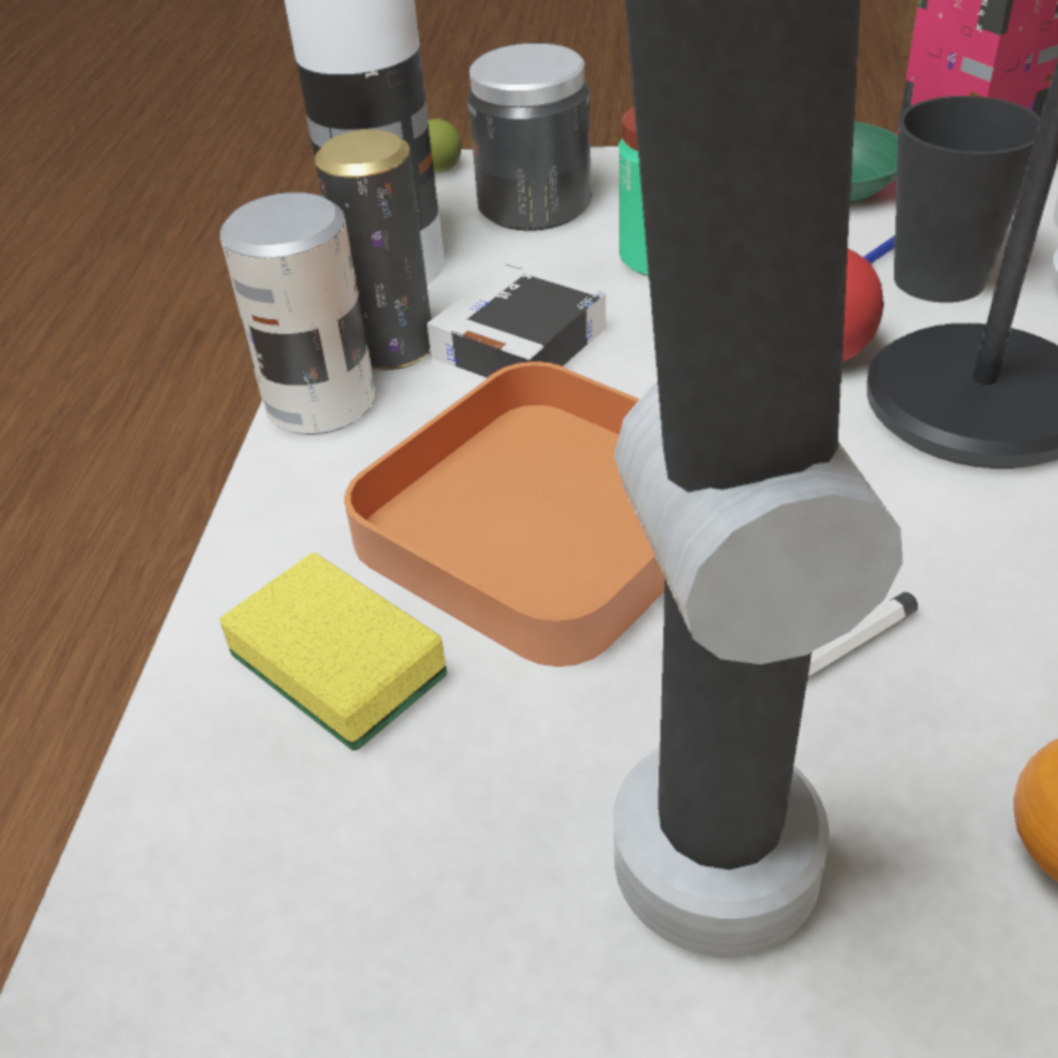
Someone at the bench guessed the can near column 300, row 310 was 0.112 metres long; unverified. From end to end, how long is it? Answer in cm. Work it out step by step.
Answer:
Distance ≈ 64.9 cm
Opposite edges: (274, 196), (333, 431)
Span in the image = √((333 - 274)² + (431 - 196)²) = 242 px
Focal length ≈ 1170 px
Real span = distance × span in the image / focal length = 64.9 × 242 / 1170 = 13.4 cm
